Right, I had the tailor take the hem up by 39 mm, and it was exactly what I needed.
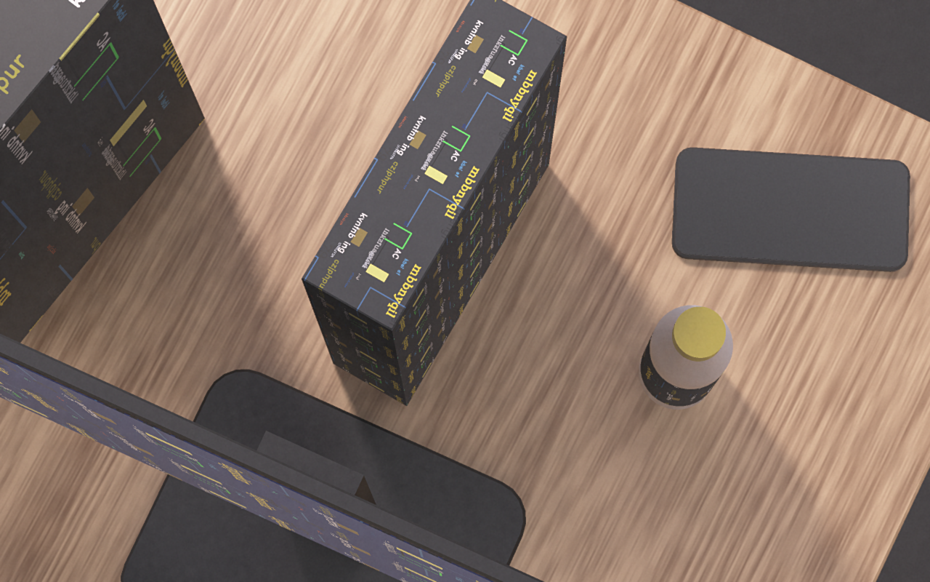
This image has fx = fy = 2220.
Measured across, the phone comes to 73 mm.
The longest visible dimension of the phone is 152 mm.
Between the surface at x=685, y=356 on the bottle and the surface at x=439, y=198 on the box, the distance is 207 mm.
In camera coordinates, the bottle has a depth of 1281 mm.
